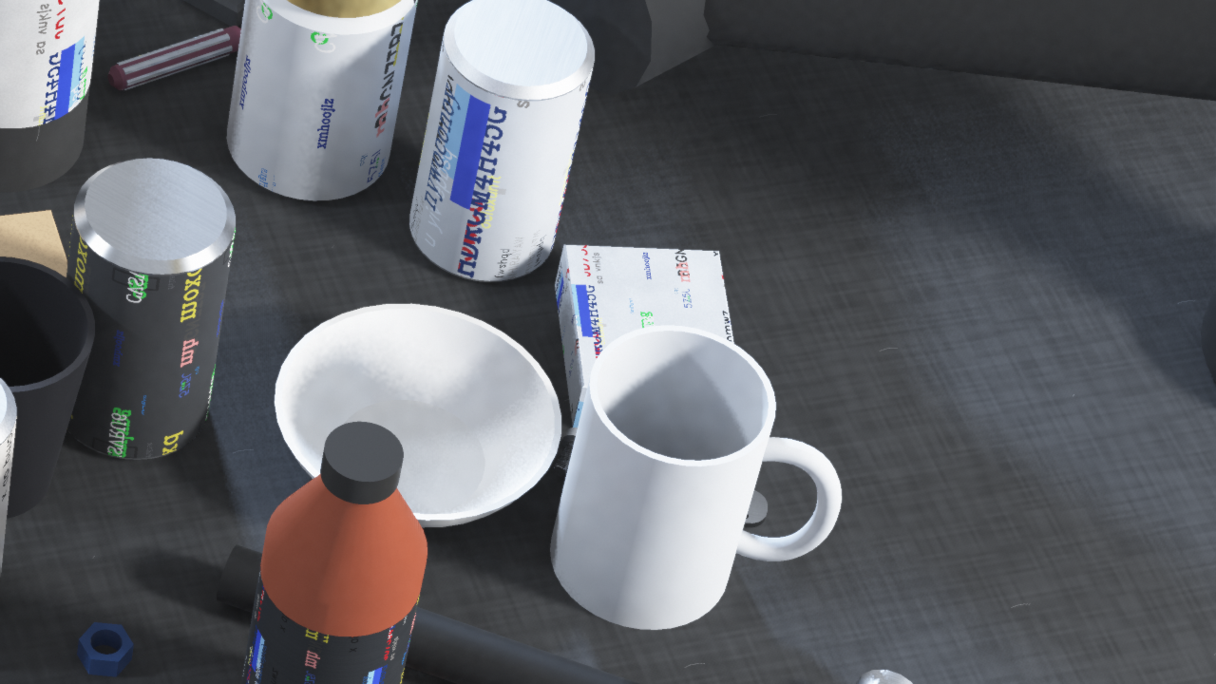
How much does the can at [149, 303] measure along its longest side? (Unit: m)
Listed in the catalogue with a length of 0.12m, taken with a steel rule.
0.12m
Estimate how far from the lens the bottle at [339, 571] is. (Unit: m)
approx. 1.5m
